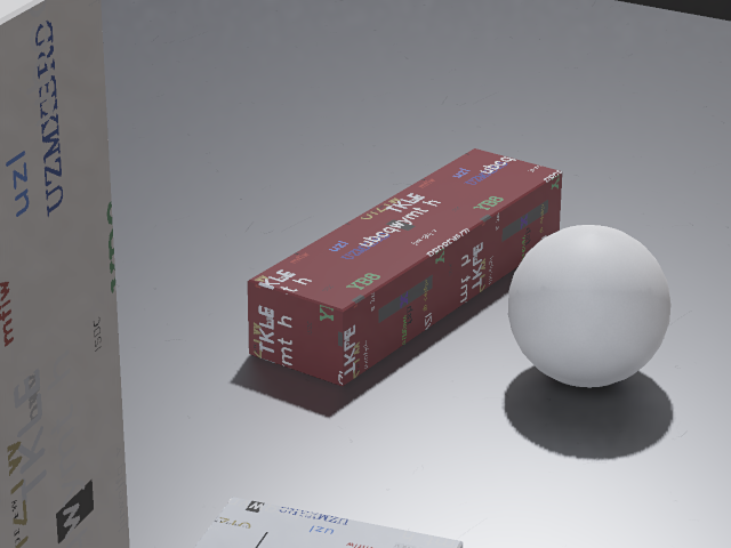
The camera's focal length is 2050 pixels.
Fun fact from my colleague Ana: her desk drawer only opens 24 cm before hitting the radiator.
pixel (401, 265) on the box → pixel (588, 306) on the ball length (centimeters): 10
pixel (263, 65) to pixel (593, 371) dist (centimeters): 43
